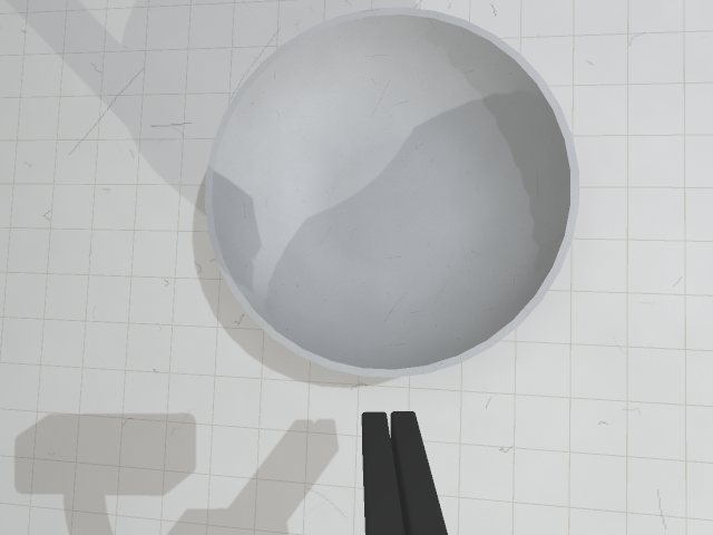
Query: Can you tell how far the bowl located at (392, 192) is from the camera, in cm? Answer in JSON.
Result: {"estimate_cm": 20.9}
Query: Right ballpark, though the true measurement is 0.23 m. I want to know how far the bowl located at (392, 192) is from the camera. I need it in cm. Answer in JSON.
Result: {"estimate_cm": 23}
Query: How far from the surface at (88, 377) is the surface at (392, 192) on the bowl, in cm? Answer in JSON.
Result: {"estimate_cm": 19.6}
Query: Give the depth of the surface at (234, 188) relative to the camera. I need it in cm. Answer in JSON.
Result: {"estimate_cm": 21.2}
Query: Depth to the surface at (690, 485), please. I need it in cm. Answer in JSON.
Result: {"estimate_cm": 20.9}
